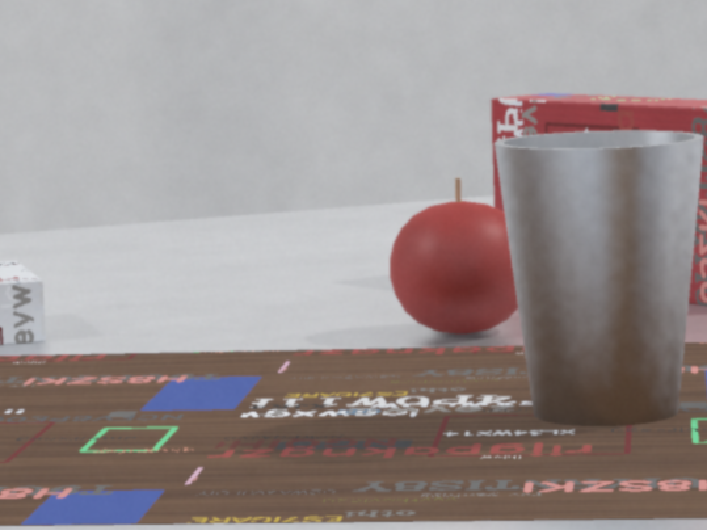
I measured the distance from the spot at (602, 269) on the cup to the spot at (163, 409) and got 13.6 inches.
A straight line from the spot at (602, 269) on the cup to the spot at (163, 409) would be 13.6 inches long.
